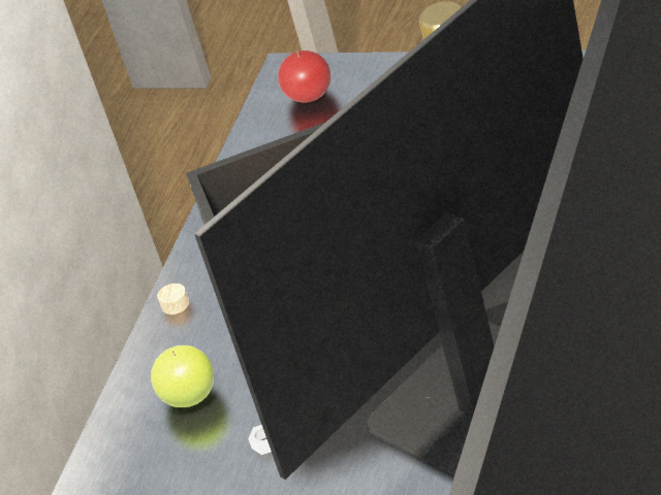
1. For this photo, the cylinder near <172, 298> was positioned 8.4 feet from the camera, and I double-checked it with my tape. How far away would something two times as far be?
16.8 feet
